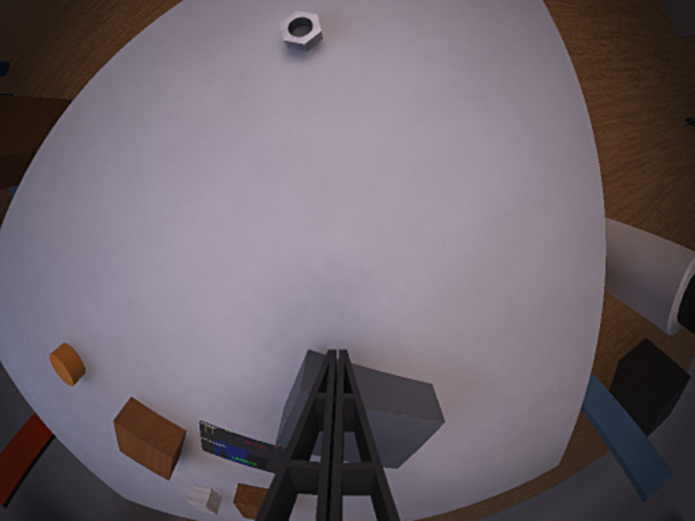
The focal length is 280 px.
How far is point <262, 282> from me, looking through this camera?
131 mm
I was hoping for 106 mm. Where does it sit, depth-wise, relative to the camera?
131 mm
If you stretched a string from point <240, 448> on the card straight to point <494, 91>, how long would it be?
294 mm
